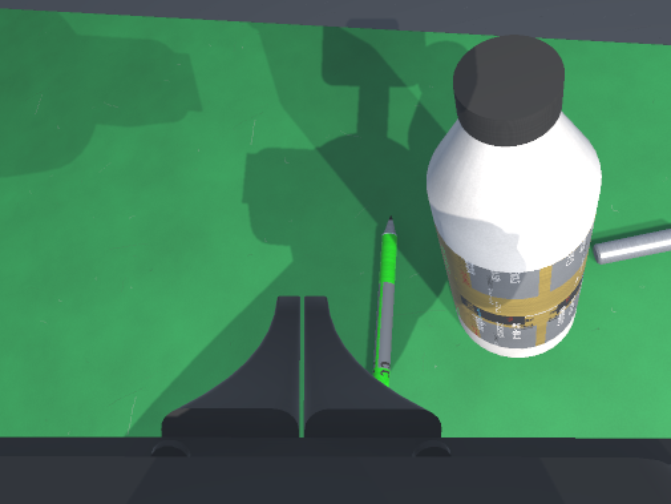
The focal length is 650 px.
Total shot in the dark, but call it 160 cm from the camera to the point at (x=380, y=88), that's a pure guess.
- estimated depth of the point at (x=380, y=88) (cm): 42
